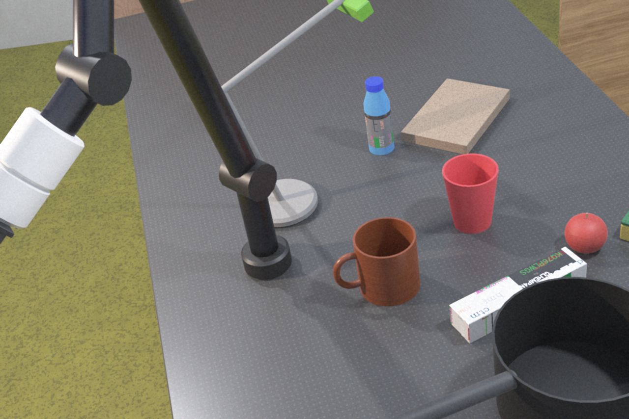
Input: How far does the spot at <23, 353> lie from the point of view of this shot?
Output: 94.6 inches.
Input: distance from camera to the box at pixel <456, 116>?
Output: 64 inches.
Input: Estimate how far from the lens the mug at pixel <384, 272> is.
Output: 49.7 inches.
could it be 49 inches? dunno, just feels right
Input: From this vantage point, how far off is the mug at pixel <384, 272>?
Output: 49.7 inches.
